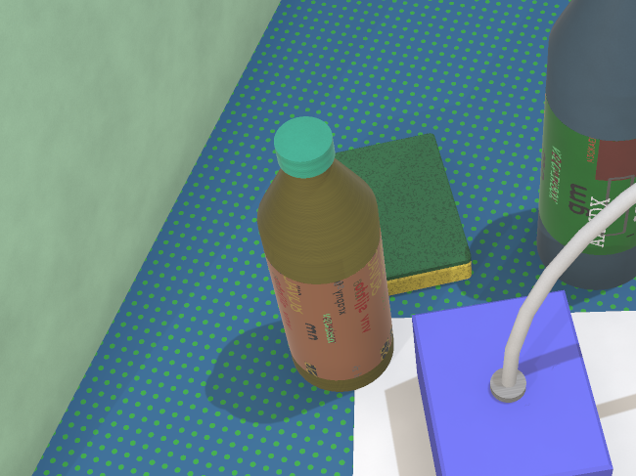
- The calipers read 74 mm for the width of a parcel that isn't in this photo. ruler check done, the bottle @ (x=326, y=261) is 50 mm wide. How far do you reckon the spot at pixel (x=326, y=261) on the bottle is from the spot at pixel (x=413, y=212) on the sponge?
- approx. 135 mm
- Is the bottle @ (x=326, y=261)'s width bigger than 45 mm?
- yes
